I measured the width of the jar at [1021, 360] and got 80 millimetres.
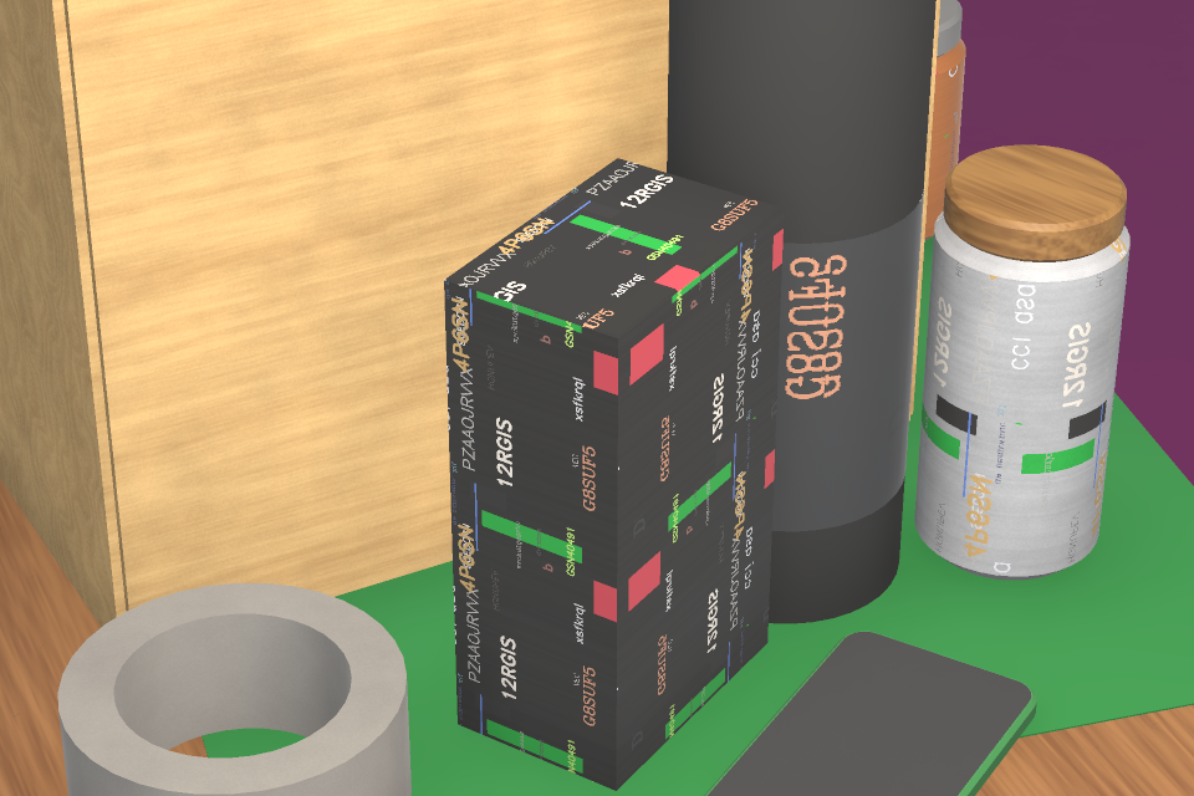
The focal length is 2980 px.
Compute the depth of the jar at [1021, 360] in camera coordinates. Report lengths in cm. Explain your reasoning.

Real span ≈ 8.0 cm, as given
Opposite edges: (926, 354), (1116, 370)
Span in the image = √((1116 - 926)² + (370 - 354)²) = 191 px
Depth = focal length · real span / span in the image = 2980 · 8.0 / 191 = 124.8 cm
